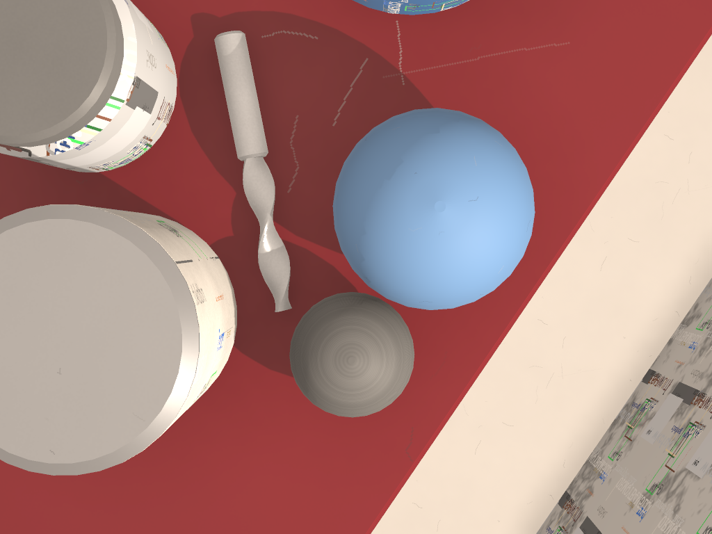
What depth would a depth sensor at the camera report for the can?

31.8 centimetres

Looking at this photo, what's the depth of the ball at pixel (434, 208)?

36.1 centimetres

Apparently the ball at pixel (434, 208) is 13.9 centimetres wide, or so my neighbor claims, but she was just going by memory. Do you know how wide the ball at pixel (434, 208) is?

6.4 centimetres

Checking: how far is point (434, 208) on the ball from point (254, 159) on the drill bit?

8.5 centimetres

